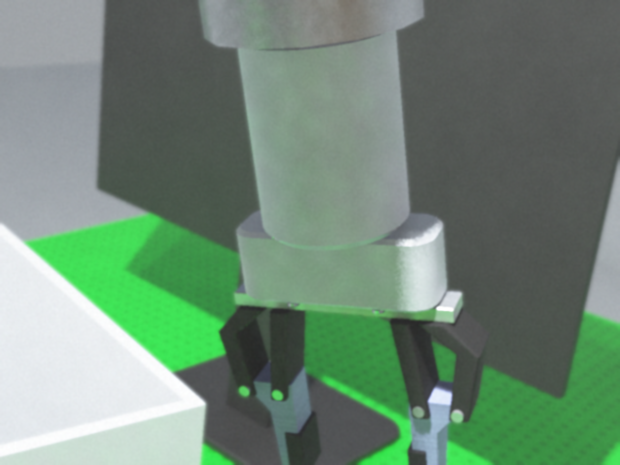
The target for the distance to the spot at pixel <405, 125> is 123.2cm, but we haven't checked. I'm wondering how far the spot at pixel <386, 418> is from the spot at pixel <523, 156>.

34.5cm

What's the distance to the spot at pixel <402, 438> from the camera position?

90cm

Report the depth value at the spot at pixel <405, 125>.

73.8cm

